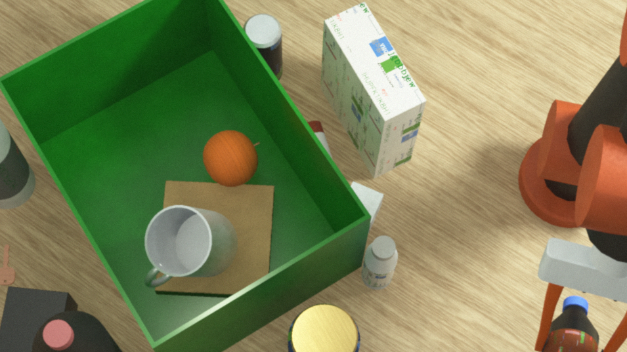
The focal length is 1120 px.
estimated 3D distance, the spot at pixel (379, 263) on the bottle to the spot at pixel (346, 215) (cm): 7
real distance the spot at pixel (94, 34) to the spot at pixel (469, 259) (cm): 59
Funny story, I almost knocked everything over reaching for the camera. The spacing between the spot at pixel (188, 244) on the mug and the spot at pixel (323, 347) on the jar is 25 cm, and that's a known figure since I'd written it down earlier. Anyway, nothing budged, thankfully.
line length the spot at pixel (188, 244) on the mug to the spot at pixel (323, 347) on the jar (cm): 25
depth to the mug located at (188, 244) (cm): 141
